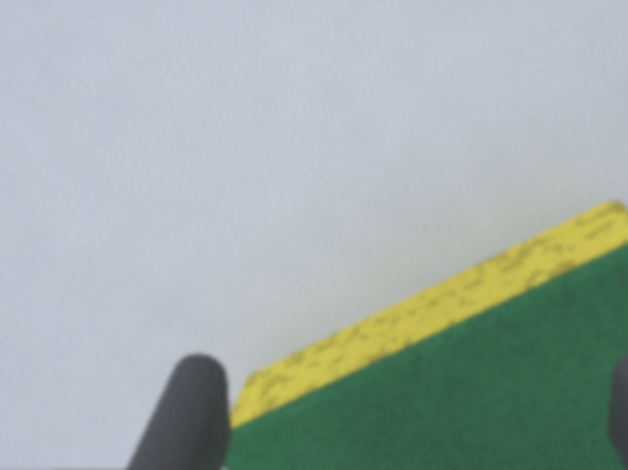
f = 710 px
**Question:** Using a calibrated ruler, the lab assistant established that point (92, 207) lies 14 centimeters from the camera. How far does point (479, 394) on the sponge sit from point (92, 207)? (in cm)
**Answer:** 8

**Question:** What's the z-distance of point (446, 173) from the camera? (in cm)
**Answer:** 12.7

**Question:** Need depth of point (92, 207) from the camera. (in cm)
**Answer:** 14

